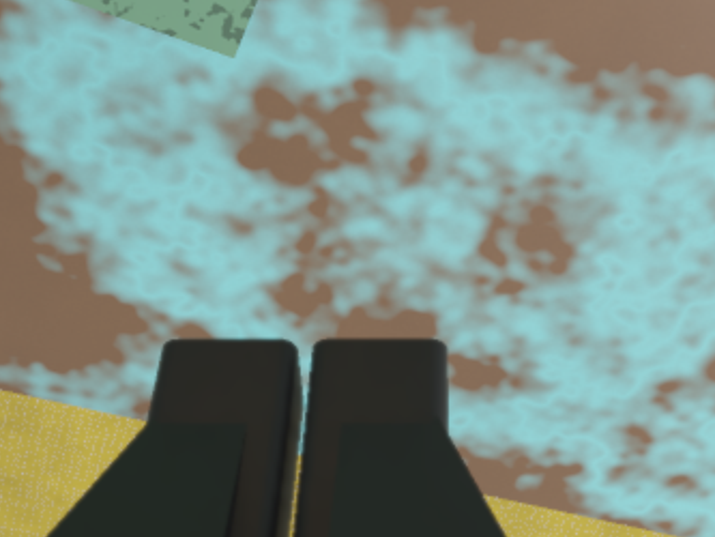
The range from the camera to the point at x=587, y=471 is 31.1 cm.
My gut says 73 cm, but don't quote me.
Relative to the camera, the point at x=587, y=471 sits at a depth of 31.1 cm.
